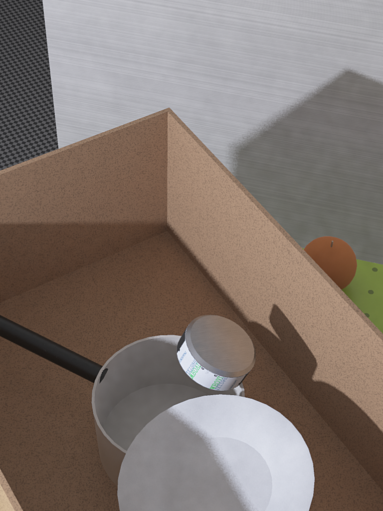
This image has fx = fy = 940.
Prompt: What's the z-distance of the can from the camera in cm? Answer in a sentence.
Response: The scene depth at the can is 103 cm.

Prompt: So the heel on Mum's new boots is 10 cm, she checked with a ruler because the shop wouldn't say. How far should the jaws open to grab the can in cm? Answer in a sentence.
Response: Width-wise, the can comes in at 8 cm.

